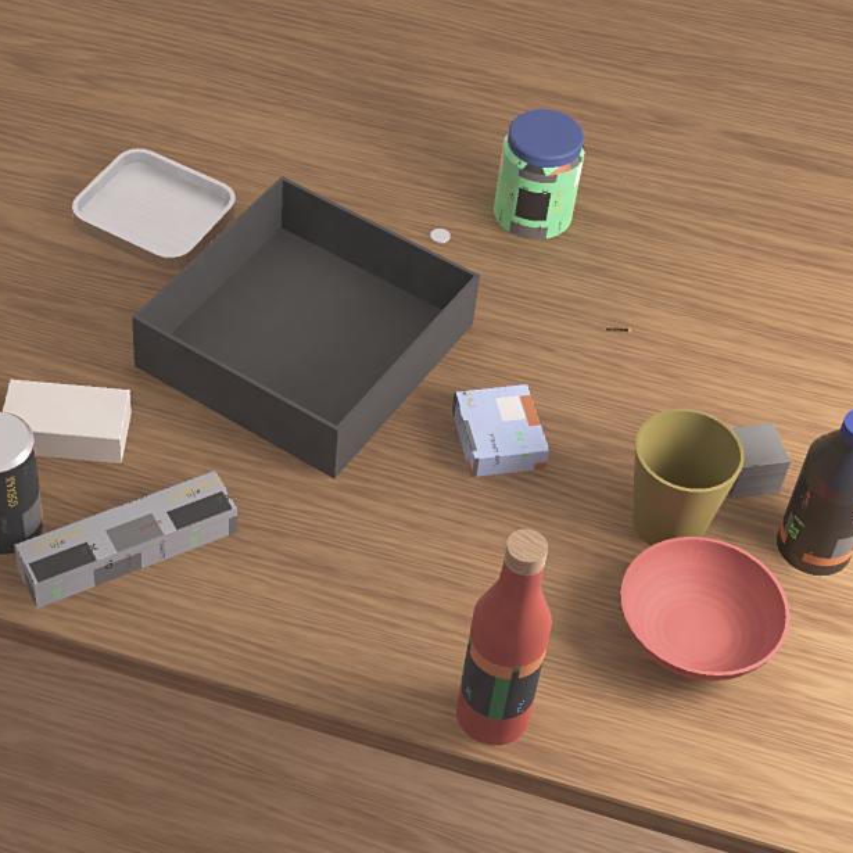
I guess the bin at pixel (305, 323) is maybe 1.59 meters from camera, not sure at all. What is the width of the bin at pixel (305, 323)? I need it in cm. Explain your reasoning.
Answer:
Distance from the camera ≈ 179.1 cm
Edges: (195, 258), (418, 383)
Size in pixels = sqrt((418 - 195)^2 + (383 - 258)^2) = 256 px
Focal length ≈ 1910 px
Actual size = distance from the camera * size in pixels / focal length = 179.1 * 256 / 1910 = 24.0 cm
